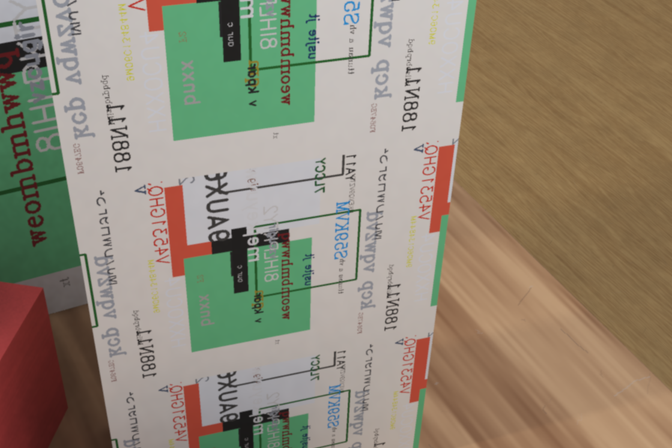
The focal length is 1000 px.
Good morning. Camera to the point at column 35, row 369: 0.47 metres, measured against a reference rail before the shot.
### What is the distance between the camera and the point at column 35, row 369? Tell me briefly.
It's 0.47 metres away.

